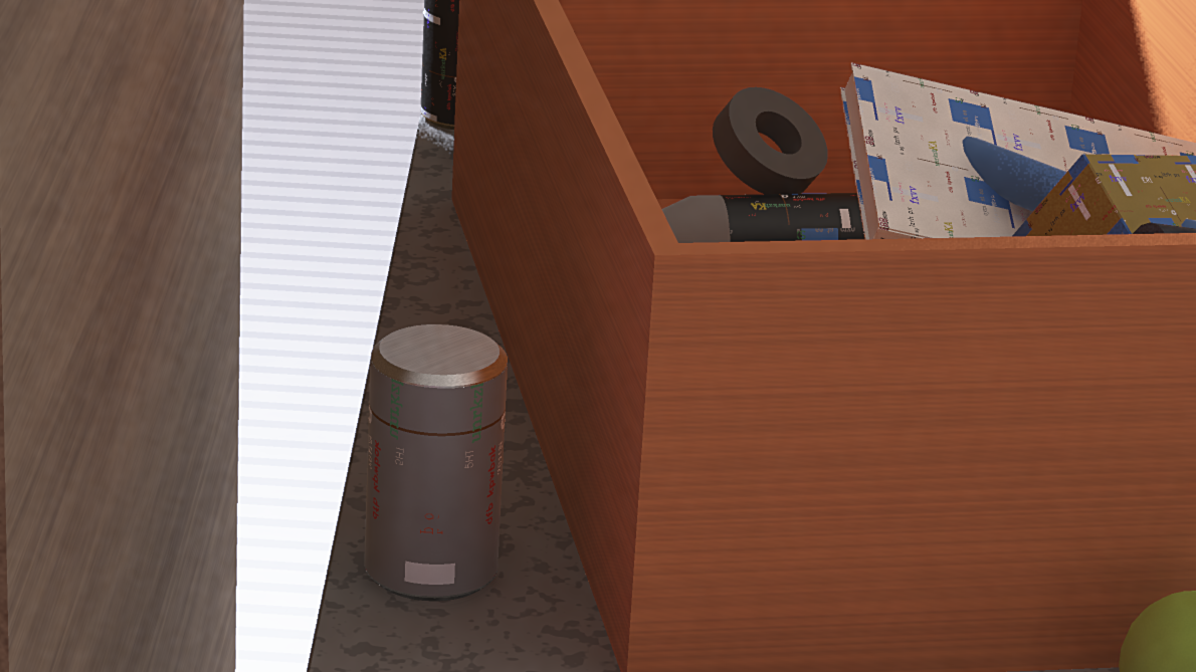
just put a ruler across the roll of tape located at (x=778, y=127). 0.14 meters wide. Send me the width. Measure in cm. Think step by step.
Real span = 14.0 cm, as given
No estimate is needed, so the answer is 14.0 cm.
